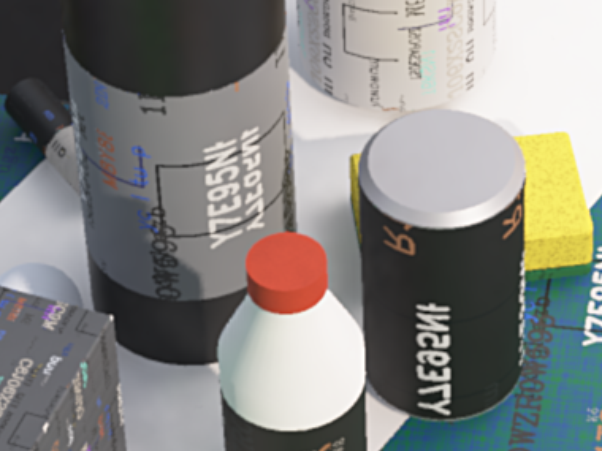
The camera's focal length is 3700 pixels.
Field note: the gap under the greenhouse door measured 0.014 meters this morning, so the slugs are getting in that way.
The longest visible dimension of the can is 0.13 meters.
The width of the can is 0.06 meters.
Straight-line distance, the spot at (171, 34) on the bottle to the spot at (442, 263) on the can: 0.14 meters.
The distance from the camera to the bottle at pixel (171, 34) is 1.41 meters.
